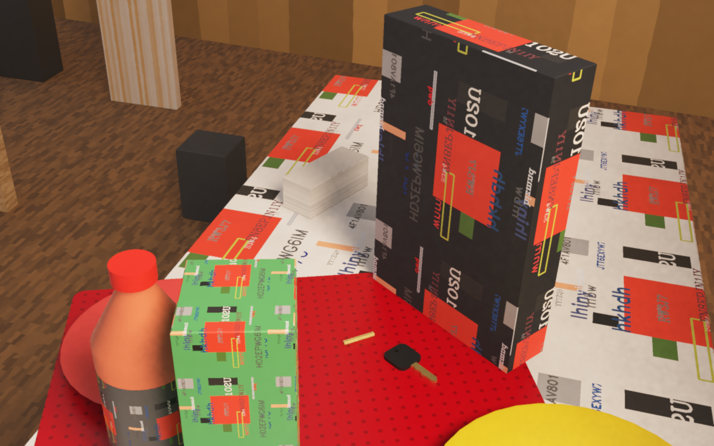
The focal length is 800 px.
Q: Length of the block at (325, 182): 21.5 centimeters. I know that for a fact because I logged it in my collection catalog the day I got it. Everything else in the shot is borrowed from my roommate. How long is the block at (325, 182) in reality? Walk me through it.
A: Real span = 21.5 cm (your figure)
Answer: 21.5 cm
